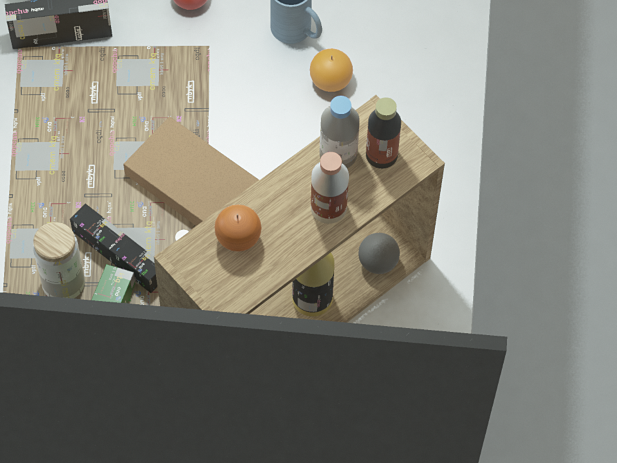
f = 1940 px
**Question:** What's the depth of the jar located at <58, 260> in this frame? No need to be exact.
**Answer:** Roughly 3 m from the viewpoint.

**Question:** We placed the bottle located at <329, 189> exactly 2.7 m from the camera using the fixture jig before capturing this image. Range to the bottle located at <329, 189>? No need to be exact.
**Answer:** According to the information above, 2.7 m.

